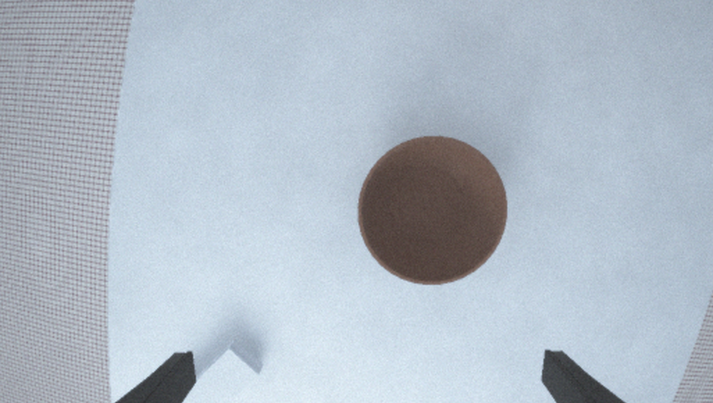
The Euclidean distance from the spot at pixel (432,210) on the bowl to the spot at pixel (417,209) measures 1.3 cm.
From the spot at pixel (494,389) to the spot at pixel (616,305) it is 14.8 cm.
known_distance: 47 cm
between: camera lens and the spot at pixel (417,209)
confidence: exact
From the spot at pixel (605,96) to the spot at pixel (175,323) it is 49.2 cm.
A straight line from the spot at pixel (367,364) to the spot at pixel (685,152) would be 40.6 cm long.
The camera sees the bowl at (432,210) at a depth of 47 cm.
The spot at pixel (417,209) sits 47 cm from the camera.
